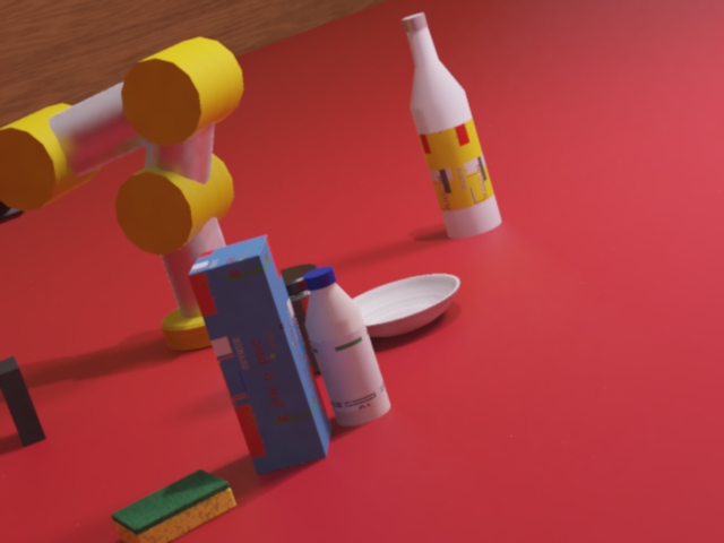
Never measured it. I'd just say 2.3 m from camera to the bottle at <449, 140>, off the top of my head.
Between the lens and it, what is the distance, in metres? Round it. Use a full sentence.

The depth of the bottle at <449, 140> is 1.9 m.

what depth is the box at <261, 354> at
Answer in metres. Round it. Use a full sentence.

The box at <261, 354> sits 1.3 m from the camera.

